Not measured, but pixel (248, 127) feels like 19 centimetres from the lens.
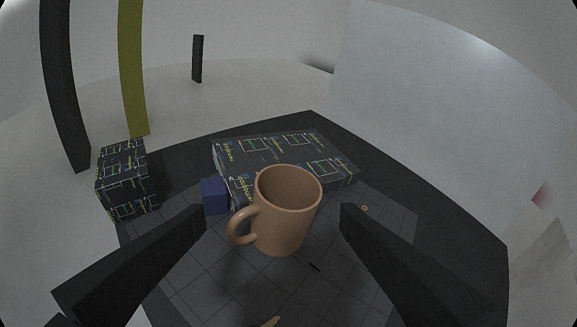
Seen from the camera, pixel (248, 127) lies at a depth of 48.6 centimetres.
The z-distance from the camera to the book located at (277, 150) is 37.3 centimetres.
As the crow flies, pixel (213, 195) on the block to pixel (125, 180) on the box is 11.9 centimetres.
